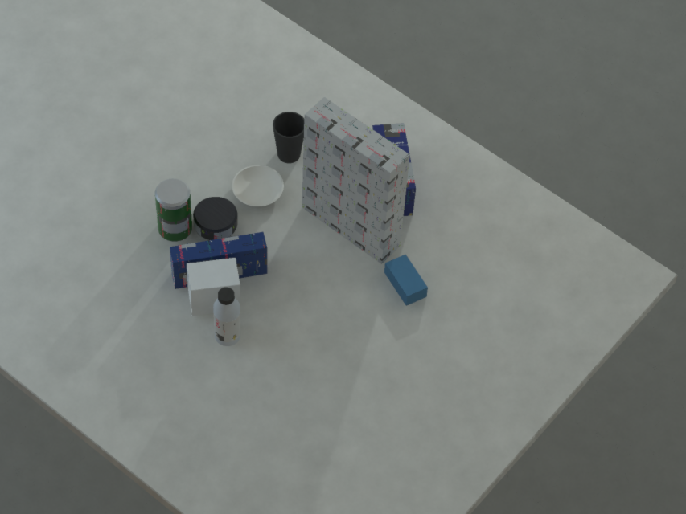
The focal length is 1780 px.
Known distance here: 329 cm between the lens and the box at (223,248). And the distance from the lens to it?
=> 329 cm
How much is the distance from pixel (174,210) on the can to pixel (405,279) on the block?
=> Around 45 cm
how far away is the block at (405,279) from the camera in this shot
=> Around 333 cm
